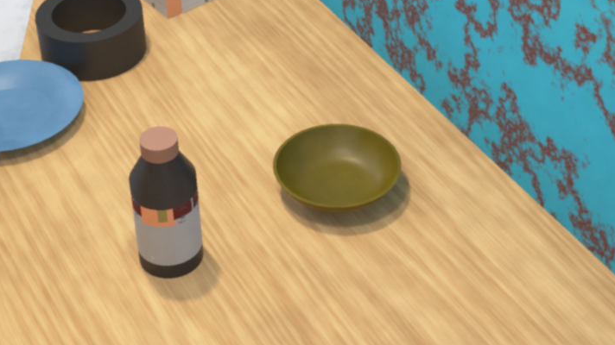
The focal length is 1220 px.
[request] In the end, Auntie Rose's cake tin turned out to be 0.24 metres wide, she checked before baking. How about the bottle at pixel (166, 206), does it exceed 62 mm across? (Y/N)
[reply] N
